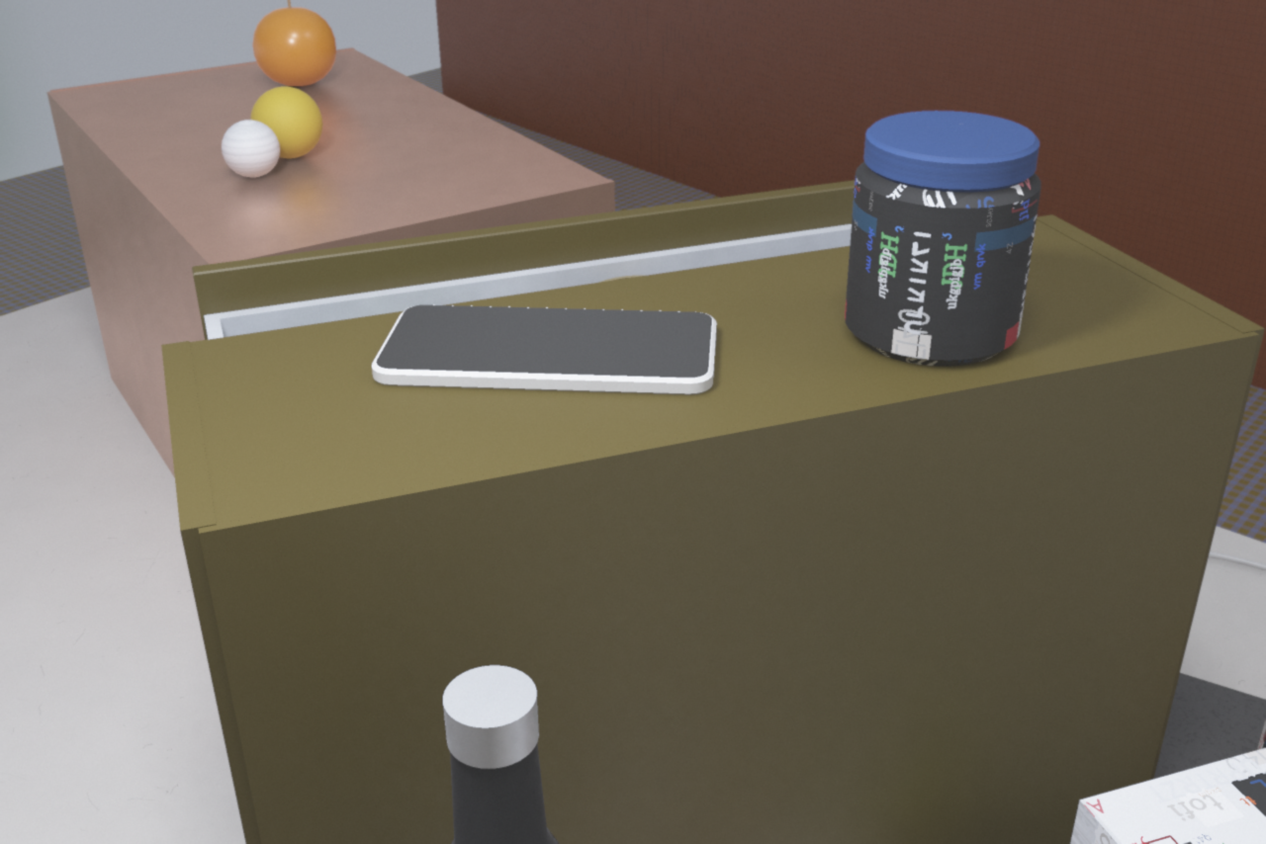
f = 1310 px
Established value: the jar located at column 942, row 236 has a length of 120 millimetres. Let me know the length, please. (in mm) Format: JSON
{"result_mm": 120}
